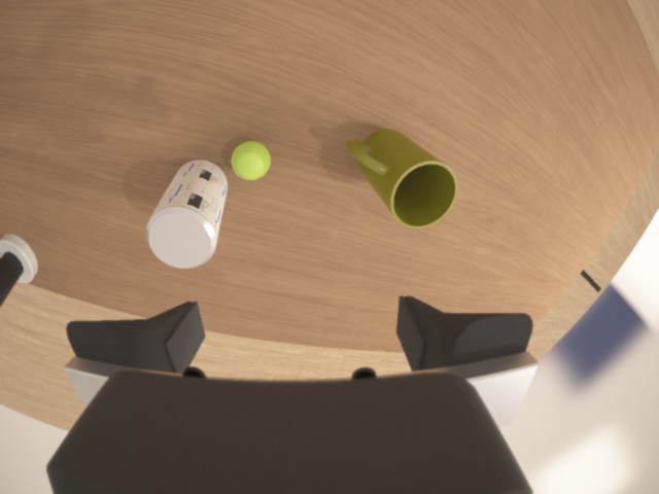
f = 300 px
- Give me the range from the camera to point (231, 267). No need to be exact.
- approximately 42 cm
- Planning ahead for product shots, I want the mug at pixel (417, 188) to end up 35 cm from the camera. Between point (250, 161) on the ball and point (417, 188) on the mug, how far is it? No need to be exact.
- approximately 19 cm
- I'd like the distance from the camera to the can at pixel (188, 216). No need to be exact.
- approximately 23 cm
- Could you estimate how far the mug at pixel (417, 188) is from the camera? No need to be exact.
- approximately 34 cm
